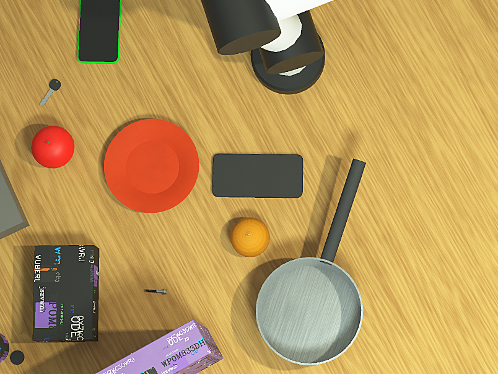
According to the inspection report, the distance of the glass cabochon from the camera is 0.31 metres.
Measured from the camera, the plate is 2.57 metres away.
